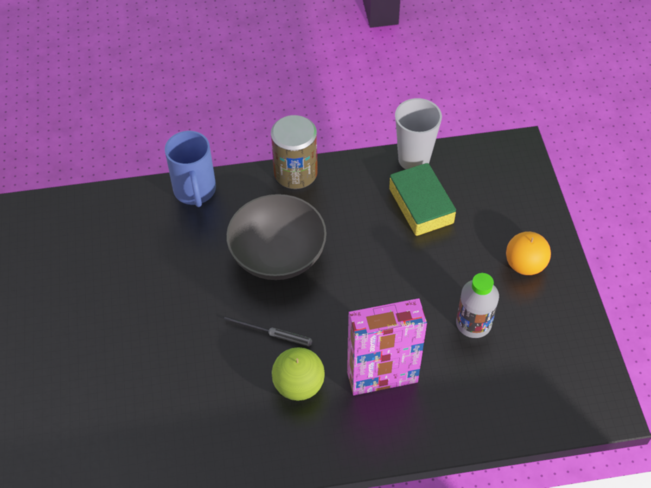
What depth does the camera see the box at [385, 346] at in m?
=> 1.38 m
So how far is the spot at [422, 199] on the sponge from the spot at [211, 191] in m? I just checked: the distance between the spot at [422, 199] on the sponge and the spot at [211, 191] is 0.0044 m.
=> It looks closer to 0.35 m, so I'd double-check that 0.0044 m.
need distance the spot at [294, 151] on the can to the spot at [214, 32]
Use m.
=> 1.35 m
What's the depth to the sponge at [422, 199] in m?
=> 1.65 m
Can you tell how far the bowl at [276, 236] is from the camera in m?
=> 1.65 m
